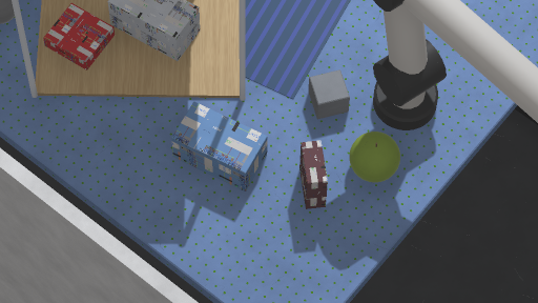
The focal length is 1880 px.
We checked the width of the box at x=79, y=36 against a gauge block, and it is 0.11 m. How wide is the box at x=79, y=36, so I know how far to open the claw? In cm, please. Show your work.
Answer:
Physical size = 11.0 cm (given)
There's nothing to calculate: the width is 11.0 cm.
